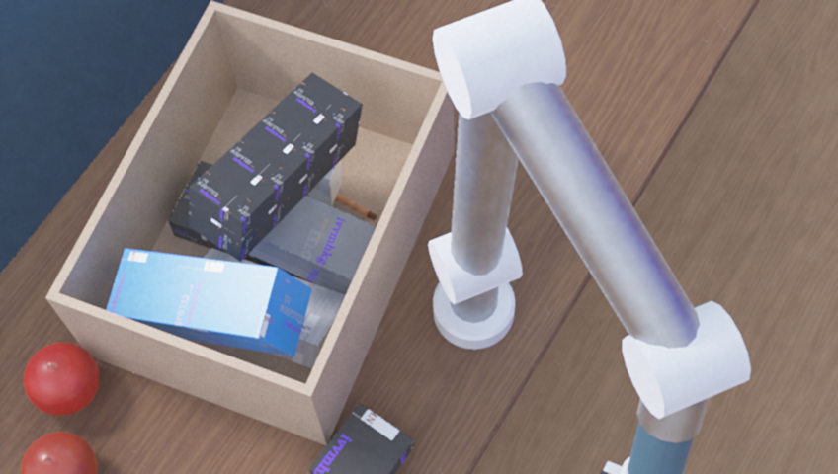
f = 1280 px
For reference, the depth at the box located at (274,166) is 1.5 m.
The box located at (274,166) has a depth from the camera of 1.5 m.
